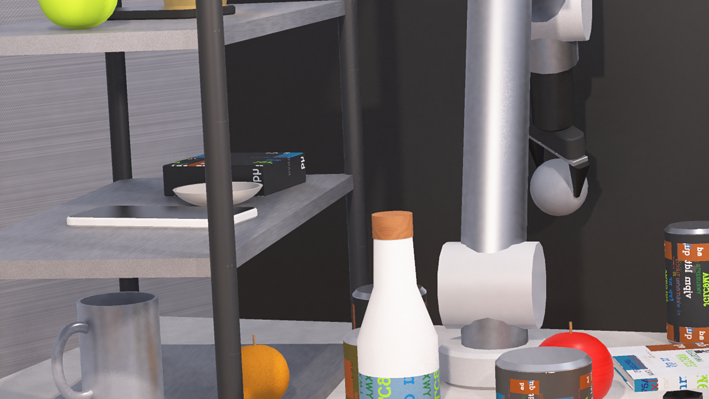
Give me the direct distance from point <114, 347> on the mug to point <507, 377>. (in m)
0.4
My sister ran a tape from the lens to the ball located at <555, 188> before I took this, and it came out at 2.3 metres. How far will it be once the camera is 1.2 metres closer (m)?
1.1
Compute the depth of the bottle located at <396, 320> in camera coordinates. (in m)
1.5
